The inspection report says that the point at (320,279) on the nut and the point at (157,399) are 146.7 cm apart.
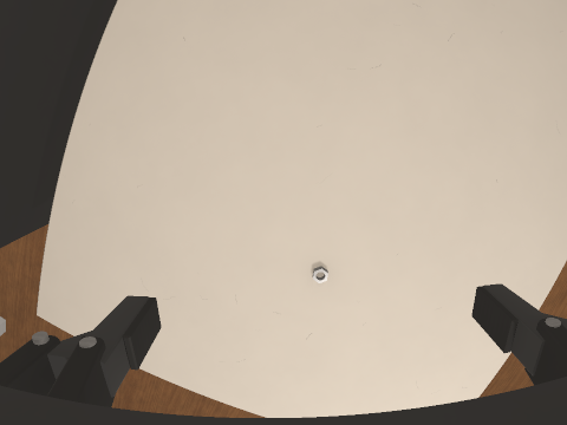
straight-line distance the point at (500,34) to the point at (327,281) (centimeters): 35.3
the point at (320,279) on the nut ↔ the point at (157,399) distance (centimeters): 146.7
